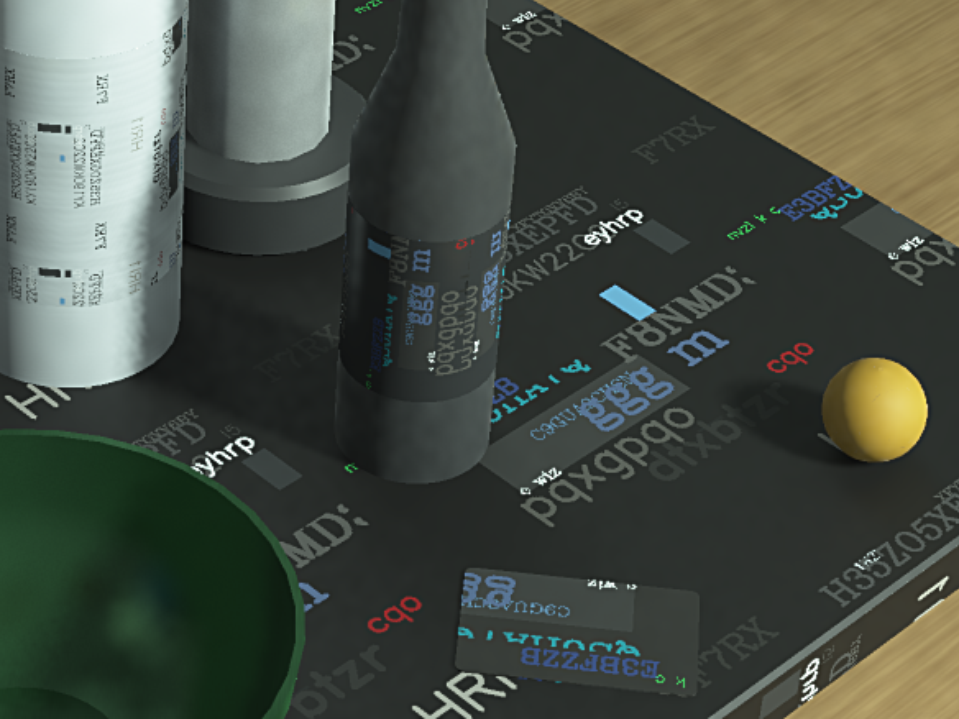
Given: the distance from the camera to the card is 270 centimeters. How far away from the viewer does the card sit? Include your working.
Depth = 270.0 cm (from the question)
Answer: 270.0 cm
